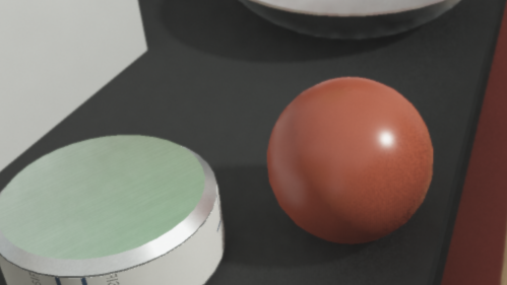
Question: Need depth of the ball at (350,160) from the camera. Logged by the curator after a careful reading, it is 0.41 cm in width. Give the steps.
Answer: 0.41 cm can't be right, so I'll go by the picture.
Actual size ≈ 6.3 cm
Opposite edges: (267, 160), (432, 160)
Size in pixels = 432 − 267 = 165 px
Focal length ≈ 830 px
Distance = focal length × actual size ÷ size in pixels = 830 × 6.3 ÷ 165 = 31.7 cm
